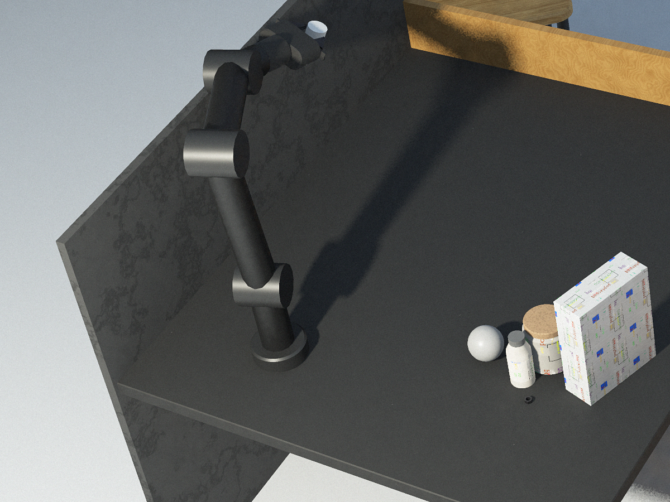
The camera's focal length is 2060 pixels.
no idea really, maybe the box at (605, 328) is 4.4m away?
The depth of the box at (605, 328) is 3.56m.
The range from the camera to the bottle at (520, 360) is 3.66m.
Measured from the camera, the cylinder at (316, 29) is 3.99m away.
